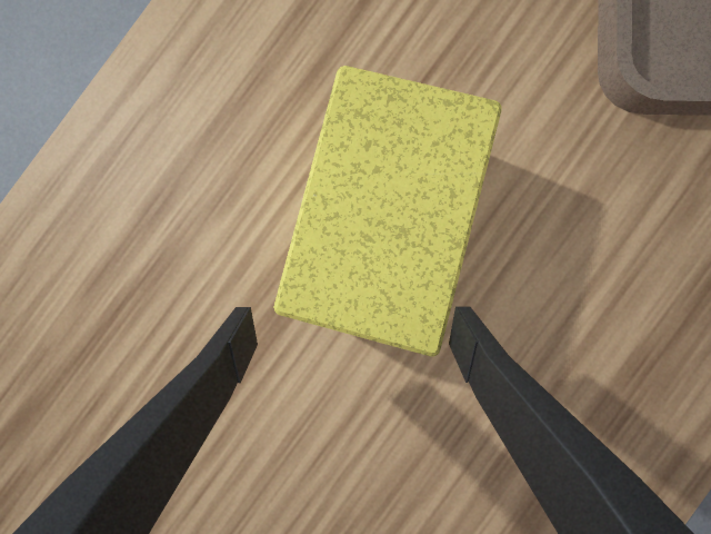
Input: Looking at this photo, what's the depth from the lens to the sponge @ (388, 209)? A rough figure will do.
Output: 12 centimeters
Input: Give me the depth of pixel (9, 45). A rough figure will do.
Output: 17 centimeters
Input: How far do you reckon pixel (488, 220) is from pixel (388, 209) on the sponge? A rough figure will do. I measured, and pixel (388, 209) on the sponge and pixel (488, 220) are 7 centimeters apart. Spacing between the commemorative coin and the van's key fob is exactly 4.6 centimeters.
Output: 7 centimeters
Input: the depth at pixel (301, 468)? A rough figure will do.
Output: 15 centimeters
